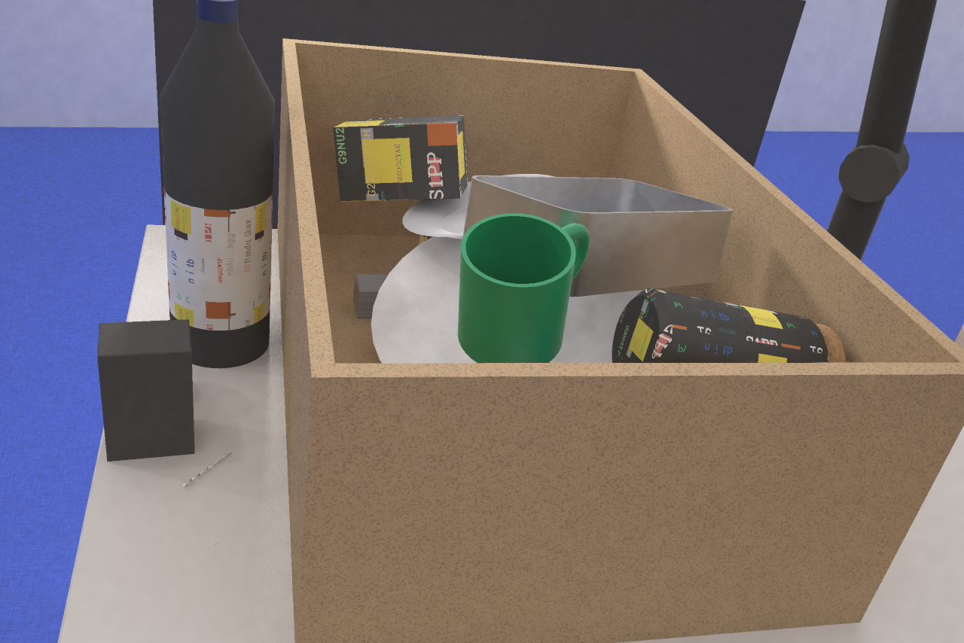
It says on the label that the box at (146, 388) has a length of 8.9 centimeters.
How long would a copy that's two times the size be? That would be 17.8 centimeters.
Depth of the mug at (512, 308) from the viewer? The camera is 47.9 centimeters from the mug at (512, 308).
